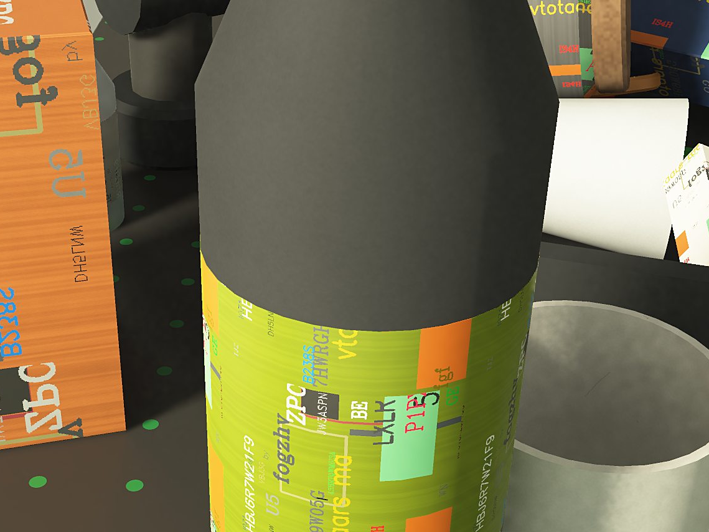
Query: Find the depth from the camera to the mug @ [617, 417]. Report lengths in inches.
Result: 15.5
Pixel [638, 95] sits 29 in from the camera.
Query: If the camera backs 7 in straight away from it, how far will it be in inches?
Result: 36
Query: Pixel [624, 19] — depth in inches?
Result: 20.5
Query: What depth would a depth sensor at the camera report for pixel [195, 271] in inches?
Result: 21.3
